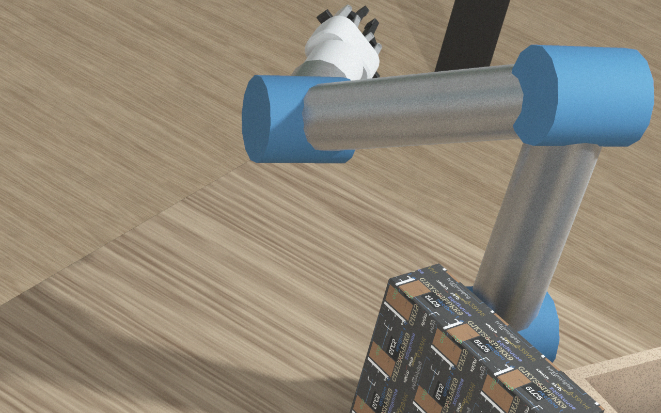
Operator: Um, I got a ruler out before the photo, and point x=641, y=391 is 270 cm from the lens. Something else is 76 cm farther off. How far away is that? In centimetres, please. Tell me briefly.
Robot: That would be 346 cm.
